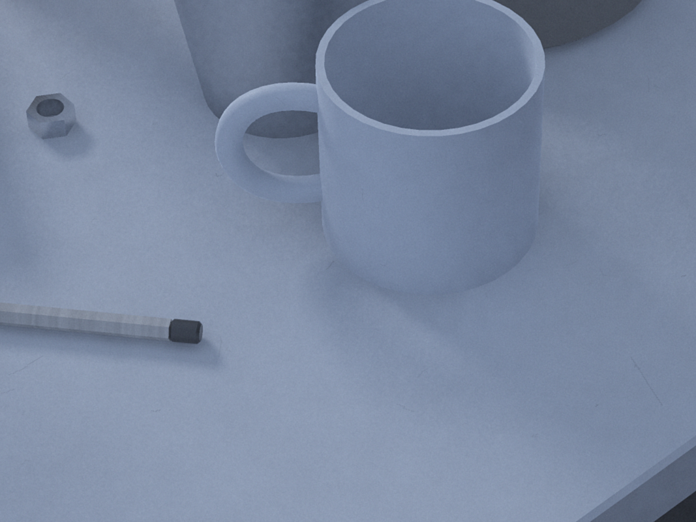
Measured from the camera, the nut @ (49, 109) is 0.907m away.
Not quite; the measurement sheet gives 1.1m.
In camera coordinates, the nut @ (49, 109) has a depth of 1.1m.
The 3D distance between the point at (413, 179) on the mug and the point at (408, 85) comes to 0.095m.
